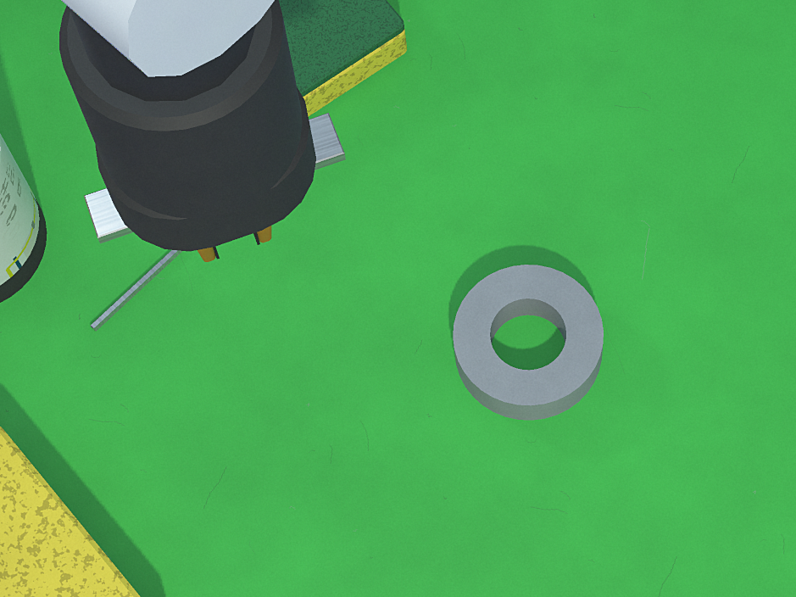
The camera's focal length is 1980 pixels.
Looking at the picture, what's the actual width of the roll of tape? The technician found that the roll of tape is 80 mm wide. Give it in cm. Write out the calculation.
True size = 8.0 cm, as given
No estimate is needed, so the answer is 8.0 cm.
